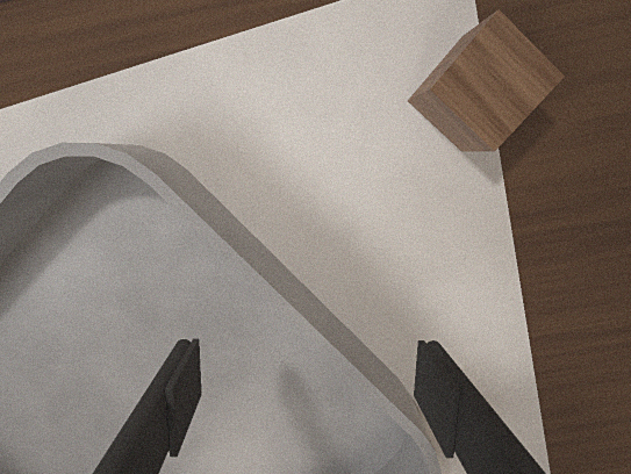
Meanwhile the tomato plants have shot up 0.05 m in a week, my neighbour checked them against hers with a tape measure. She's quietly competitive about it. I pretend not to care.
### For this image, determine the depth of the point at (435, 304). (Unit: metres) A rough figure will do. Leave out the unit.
0.25

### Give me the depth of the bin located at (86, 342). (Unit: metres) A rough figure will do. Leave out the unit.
0.24

